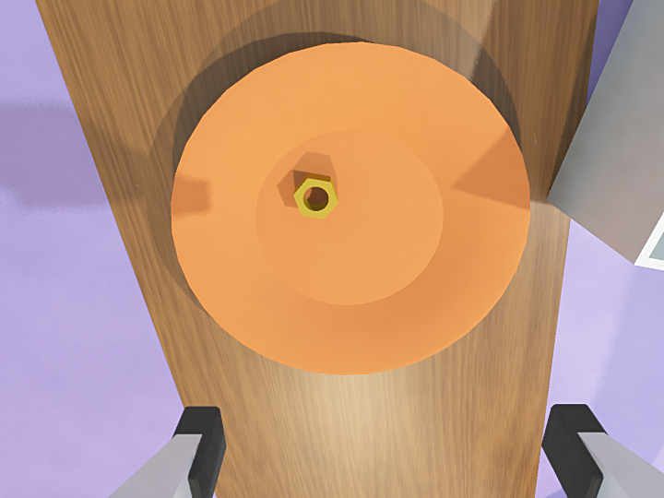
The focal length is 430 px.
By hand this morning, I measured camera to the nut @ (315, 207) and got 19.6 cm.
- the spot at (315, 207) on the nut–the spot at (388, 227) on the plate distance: 3.7 cm
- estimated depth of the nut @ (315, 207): 19.6 cm
